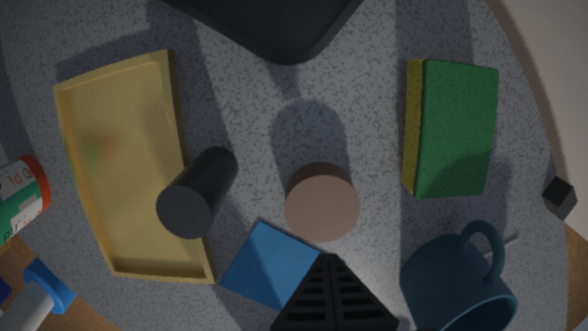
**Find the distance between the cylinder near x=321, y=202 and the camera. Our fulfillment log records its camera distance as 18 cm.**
18 cm.

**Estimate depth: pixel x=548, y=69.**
32.6 cm from the camera.

